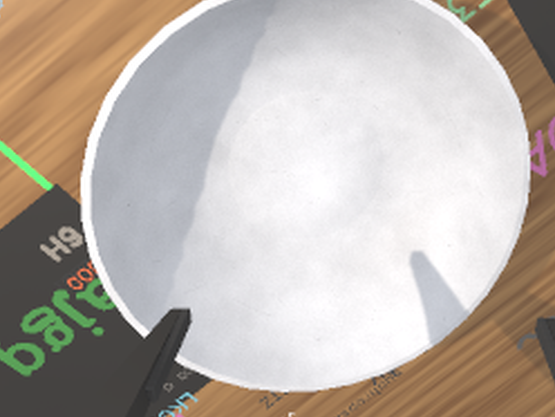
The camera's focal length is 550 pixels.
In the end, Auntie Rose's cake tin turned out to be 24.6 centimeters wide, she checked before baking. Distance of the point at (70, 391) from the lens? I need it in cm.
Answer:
30.1 cm
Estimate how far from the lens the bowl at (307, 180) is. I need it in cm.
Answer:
26 cm
